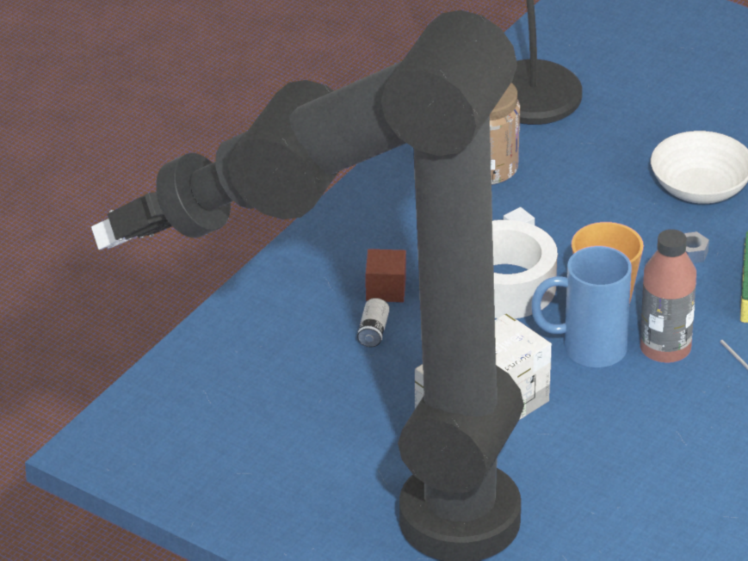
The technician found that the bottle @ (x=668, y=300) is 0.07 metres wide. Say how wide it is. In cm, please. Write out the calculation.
Actual size ≈ 7.0 cm (given)
There's nothing to calculate: the width is 7.0 cm.
